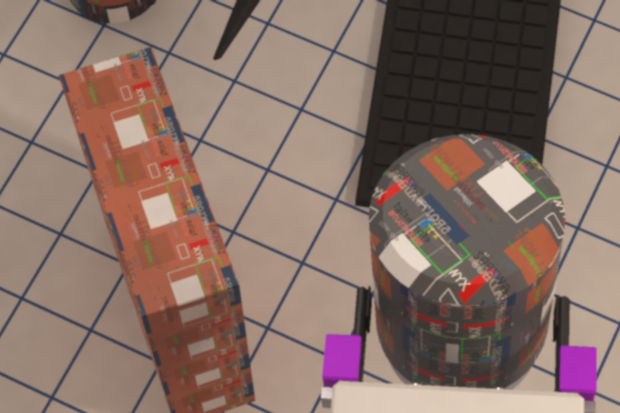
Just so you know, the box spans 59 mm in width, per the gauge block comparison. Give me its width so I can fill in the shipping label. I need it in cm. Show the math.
True size ≈ 5.9 cm, as given
There's nothing to calculate: the width is 5.9 cm.
